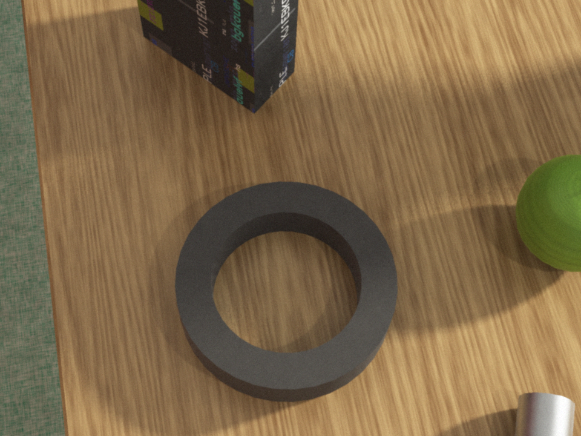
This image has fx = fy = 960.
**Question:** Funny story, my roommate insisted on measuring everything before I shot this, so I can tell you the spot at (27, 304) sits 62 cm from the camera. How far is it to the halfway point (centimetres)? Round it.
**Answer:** 31

